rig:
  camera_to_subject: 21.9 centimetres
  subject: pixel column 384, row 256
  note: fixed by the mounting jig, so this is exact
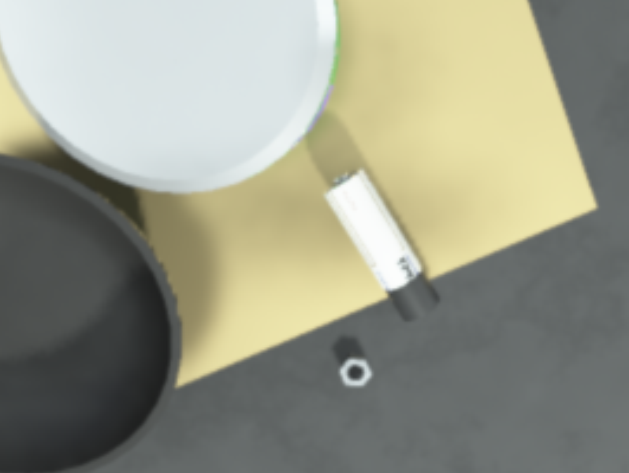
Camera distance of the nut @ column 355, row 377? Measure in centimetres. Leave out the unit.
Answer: 24.7
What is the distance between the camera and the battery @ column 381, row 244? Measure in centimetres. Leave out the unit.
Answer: 21.8
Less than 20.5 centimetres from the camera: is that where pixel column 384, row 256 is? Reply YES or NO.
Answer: NO
